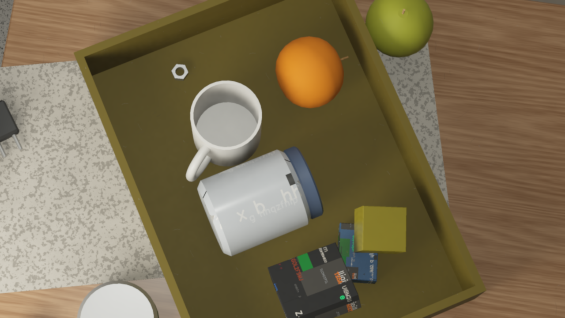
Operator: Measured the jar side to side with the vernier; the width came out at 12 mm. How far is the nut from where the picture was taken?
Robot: 149 centimetres
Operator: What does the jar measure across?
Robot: I think there's been a mix-up: it looks like 12 centimetres, not 12 mm.
